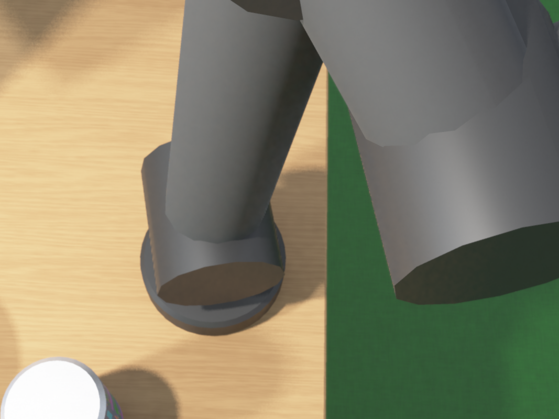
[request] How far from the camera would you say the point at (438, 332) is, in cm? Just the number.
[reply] 158.1
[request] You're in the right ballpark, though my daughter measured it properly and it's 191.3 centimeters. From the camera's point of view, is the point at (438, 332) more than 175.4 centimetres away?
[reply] Yes
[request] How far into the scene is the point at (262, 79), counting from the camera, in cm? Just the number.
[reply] 45.2
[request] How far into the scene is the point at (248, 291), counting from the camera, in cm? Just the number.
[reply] 76
